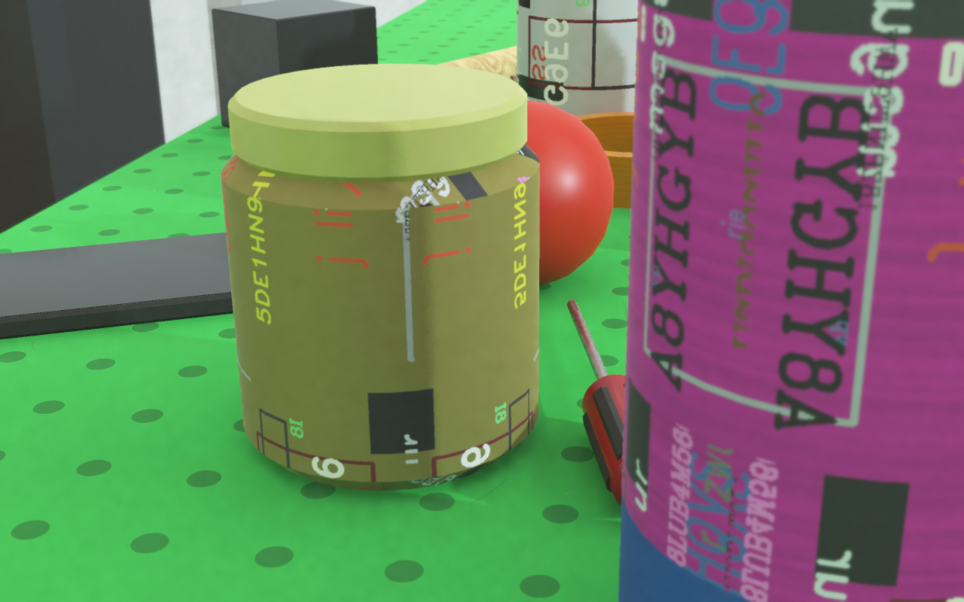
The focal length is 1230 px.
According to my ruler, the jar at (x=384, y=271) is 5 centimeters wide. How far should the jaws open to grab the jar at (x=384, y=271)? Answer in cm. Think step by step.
Real size ≈ 5.0 cm (given)
There's nothing to calculate: the width is 5.0 cm.
